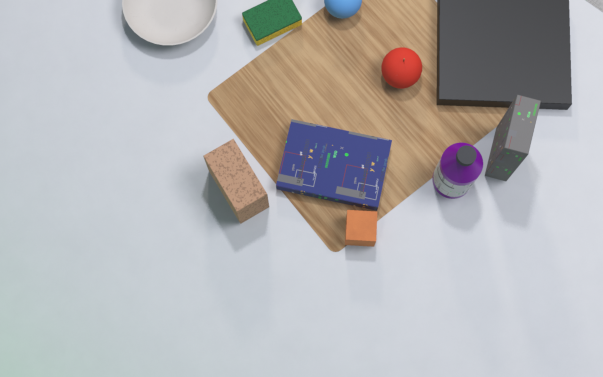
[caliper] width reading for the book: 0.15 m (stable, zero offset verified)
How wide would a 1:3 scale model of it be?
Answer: 0.05 m
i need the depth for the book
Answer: ~1.4 m
